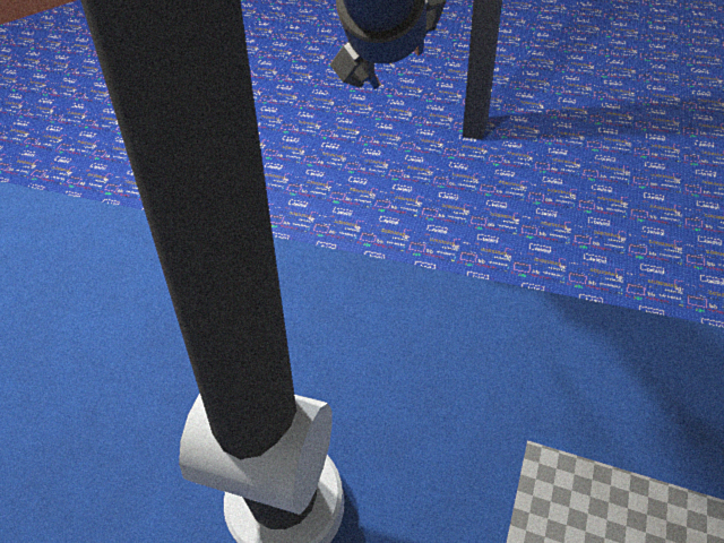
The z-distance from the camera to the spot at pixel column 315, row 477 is 20 in.
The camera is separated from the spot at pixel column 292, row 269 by 32 in.
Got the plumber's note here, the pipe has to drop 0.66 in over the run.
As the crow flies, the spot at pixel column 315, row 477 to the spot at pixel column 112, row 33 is 15 in.
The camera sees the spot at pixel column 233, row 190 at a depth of 12 in.
